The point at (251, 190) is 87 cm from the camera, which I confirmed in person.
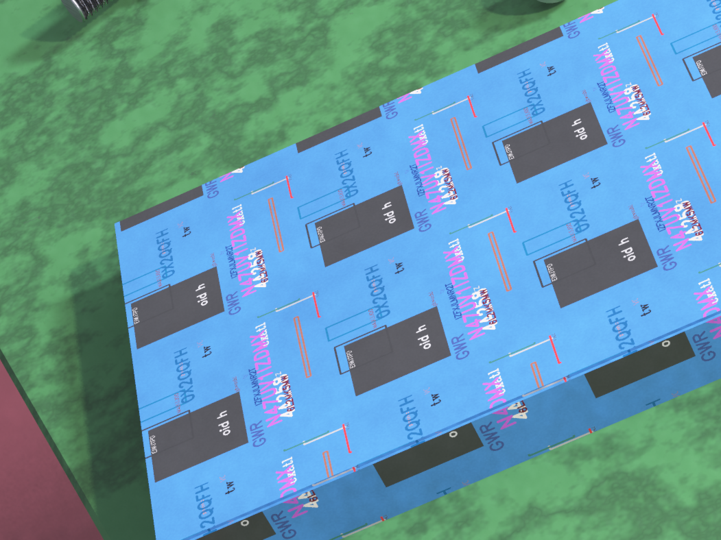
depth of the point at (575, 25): 87 cm
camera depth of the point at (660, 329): 74 cm
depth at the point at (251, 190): 87 cm
